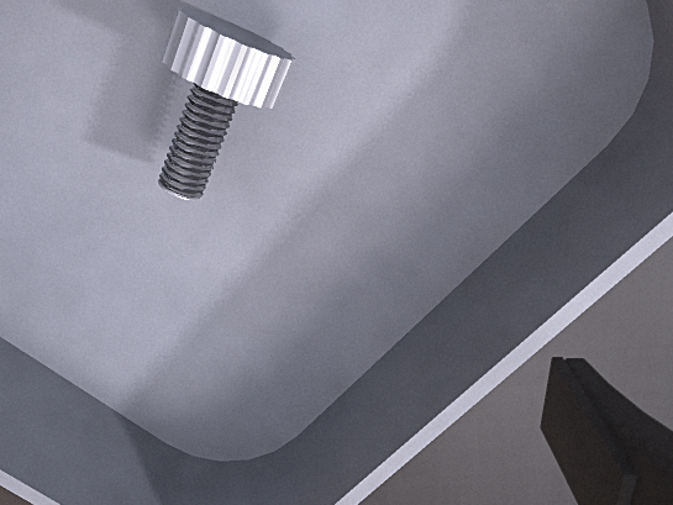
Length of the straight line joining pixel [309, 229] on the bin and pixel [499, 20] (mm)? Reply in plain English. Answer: Measured point to point, pixel [309, 229] on the bin and pixel [499, 20] are 98 millimetres apart.
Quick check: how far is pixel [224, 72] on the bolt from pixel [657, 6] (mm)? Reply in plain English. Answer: From pixel [224, 72] on the bolt to pixel [657, 6] it is 141 millimetres.
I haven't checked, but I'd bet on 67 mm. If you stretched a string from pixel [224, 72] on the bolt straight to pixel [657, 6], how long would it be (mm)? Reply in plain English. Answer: Taking depth into account, pixel [224, 72] on the bolt and pixel [657, 6] are 141 millimetres apart.
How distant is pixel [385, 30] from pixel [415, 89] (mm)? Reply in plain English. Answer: Between pixel [415, 89] and pixel [385, 30], the distance is 22 millimetres.
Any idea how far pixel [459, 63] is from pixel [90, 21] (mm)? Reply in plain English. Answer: As the crow flies, pixel [459, 63] to pixel [90, 21] is 125 millimetres.
